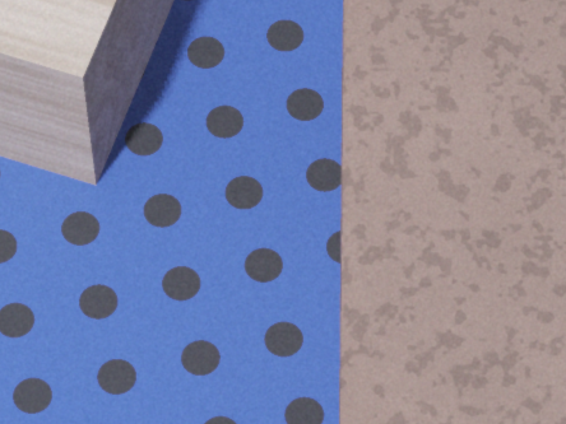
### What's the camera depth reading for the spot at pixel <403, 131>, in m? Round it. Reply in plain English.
The camera sees the spot at pixel <403, 131> at a depth of 0.64 m.

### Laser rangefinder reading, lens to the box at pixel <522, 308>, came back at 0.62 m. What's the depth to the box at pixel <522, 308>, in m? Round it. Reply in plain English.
Measured from the camera, the box at pixel <522, 308> is 0.62 m away.

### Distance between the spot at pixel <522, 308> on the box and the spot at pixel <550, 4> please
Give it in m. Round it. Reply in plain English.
The straight-line distance between the spot at pixel <522, 308> on the box and the spot at pixel <550, 4> is 0.07 m.

